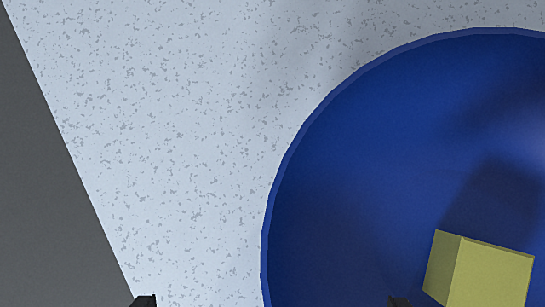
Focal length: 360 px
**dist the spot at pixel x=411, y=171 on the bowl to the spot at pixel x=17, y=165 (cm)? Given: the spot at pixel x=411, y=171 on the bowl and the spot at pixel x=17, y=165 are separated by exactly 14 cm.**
Straight line: 14 cm.

